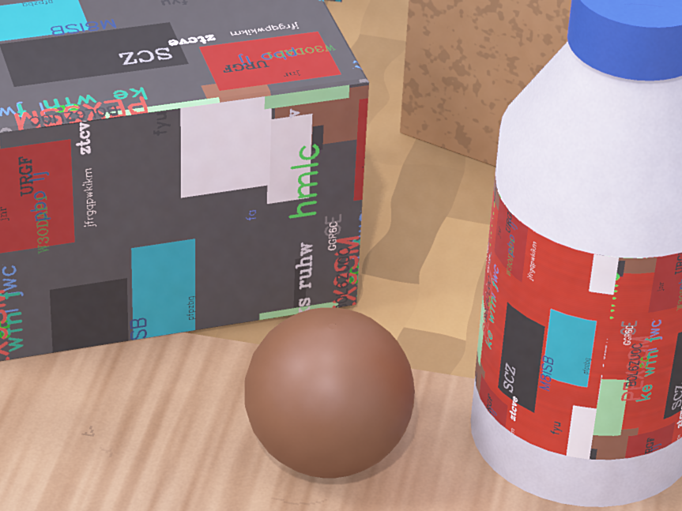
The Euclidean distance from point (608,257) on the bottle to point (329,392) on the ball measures 71 mm.
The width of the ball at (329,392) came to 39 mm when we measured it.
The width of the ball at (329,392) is 39 mm.
